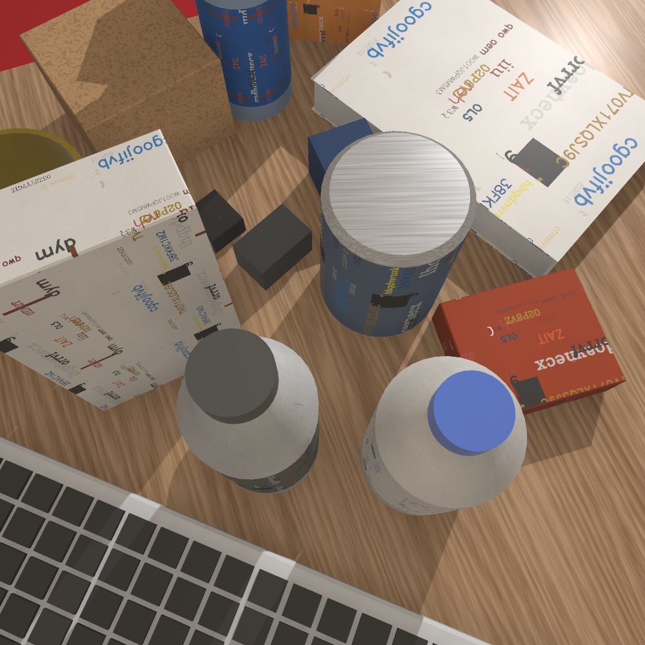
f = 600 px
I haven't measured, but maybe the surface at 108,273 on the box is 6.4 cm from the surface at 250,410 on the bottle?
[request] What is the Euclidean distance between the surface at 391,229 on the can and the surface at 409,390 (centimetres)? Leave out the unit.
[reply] 7.4
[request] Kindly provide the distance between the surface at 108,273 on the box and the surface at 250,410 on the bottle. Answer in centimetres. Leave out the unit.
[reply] 8.1
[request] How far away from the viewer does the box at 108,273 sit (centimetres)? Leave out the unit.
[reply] 22.5
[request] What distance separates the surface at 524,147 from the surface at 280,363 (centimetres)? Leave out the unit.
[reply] 24.8
